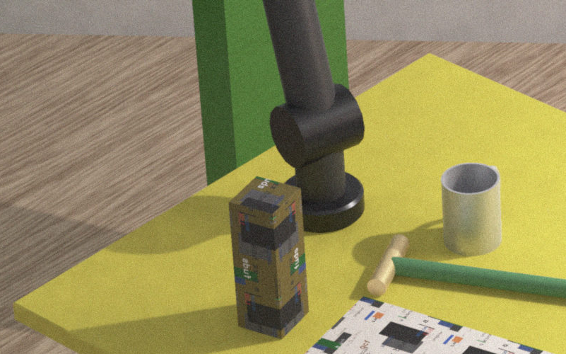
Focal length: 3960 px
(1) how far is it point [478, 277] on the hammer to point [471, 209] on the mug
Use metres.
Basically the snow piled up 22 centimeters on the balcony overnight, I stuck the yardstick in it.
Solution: 0.1 meters
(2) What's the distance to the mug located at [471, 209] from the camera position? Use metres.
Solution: 5.29 meters
